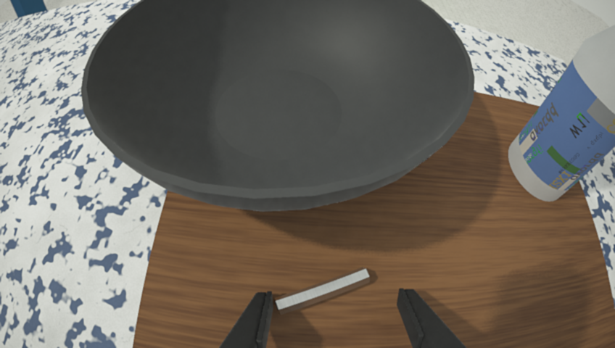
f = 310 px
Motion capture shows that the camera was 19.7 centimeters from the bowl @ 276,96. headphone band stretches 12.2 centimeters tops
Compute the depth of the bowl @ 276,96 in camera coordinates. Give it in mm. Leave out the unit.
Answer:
197
